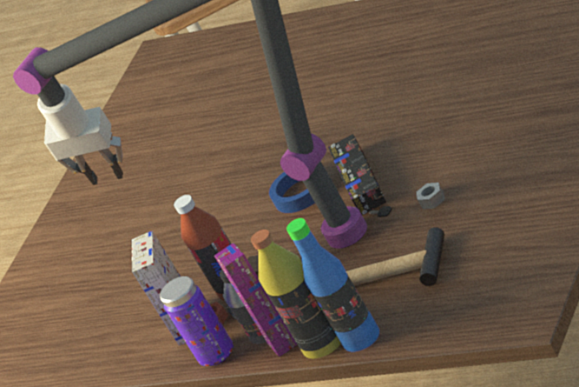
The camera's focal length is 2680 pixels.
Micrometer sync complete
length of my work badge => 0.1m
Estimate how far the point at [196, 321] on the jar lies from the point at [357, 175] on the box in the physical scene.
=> As the crow flies, the point at [357, 175] on the box to the point at [196, 321] on the jar is 0.41m.
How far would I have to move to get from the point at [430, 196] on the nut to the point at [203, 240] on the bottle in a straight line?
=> The direct distance between the point at [430, 196] on the nut and the point at [203, 240] on the bottle works out to 0.37m.
